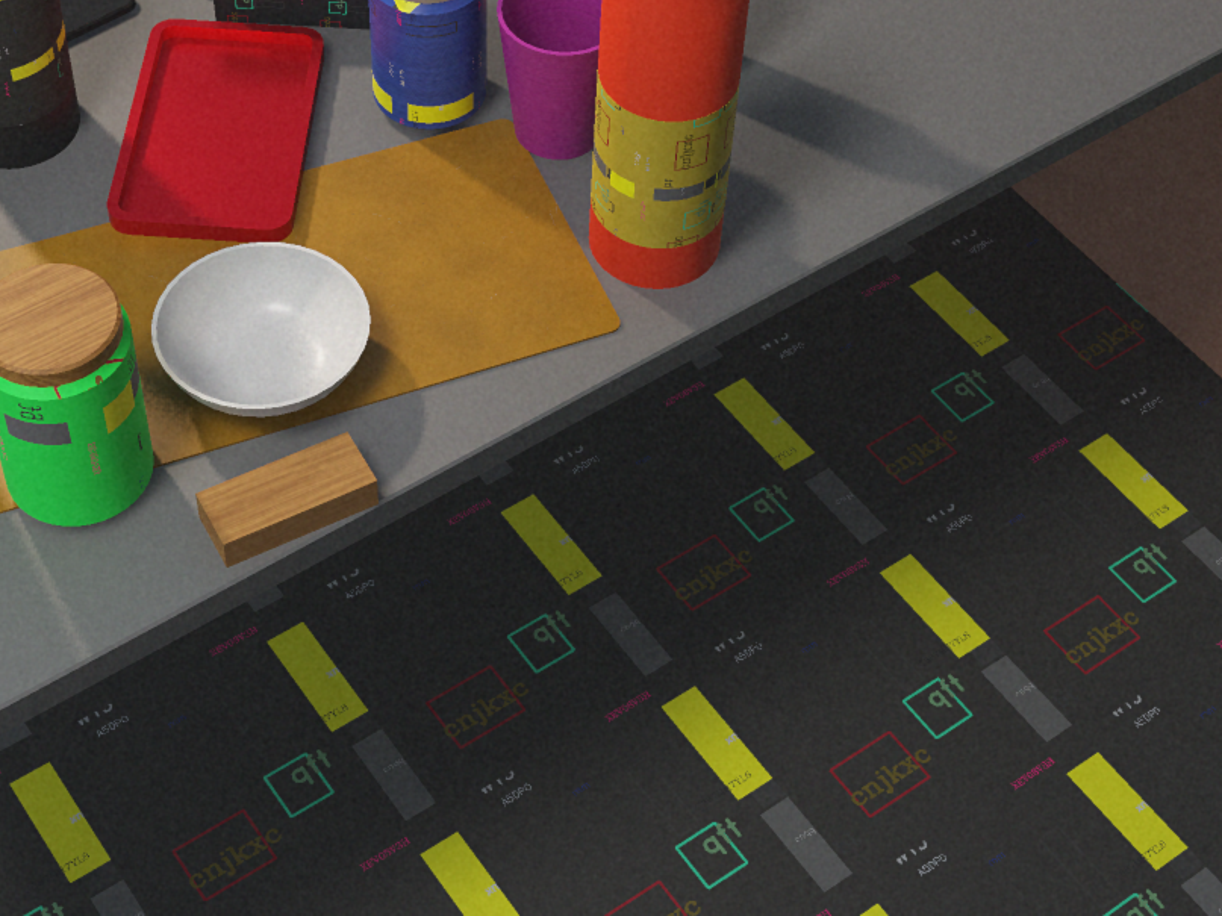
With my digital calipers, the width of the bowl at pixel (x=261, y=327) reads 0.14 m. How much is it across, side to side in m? 0.14
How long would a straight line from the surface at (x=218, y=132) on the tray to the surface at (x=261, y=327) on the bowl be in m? 0.19
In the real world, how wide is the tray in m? 0.13
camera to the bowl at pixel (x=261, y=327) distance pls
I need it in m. 1.56
